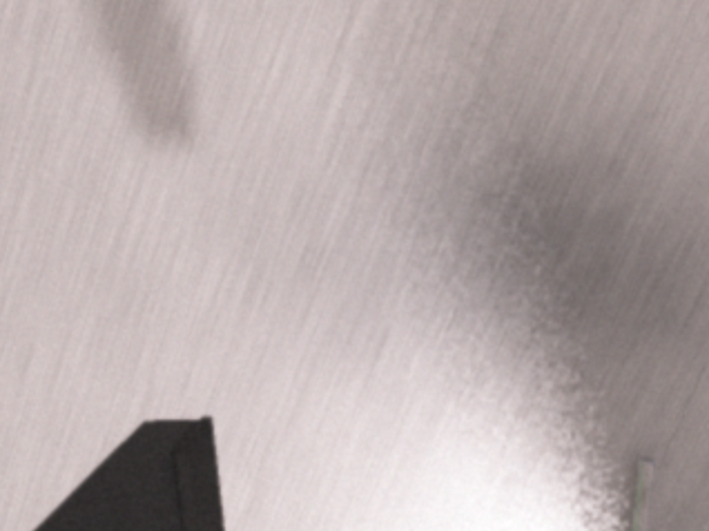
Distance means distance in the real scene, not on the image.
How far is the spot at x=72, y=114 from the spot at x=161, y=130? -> about 0.017 m
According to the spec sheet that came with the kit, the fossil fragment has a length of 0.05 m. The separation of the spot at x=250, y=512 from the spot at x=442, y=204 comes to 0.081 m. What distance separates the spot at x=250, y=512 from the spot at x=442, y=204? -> 0.081 m
